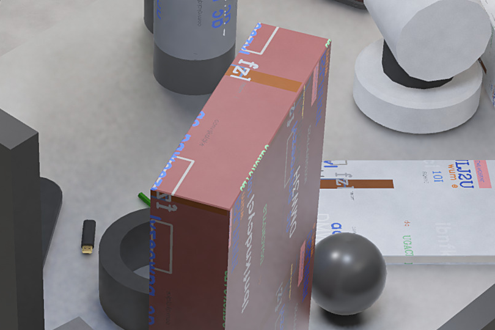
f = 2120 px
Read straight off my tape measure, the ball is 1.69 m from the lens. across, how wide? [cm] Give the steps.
Distance from the camera = 169.0 cm (given)
Edge pixels: (313, 271), (386, 276)
Size in the image = sqrt((386 - 313)**2 + (276 - 271)**2) = 73 px
Actual size = distance from the camera * size in the image / focal length = 169.0 * 73 / 2120 = 5.8 cm
